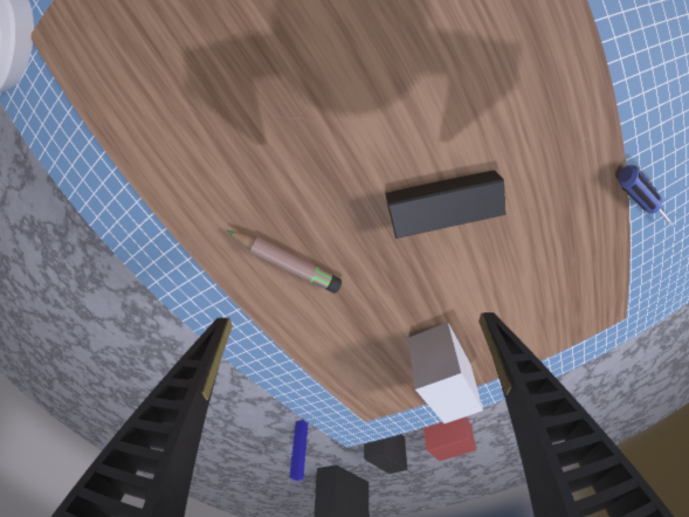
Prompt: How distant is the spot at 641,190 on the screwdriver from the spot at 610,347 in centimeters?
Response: 23.5

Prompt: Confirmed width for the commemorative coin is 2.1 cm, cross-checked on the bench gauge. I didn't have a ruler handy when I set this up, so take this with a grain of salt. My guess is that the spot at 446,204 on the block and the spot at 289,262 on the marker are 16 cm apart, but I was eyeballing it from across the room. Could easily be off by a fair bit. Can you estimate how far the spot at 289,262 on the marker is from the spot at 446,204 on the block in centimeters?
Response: 11.3

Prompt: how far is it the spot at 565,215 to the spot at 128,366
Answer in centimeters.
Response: 231.2

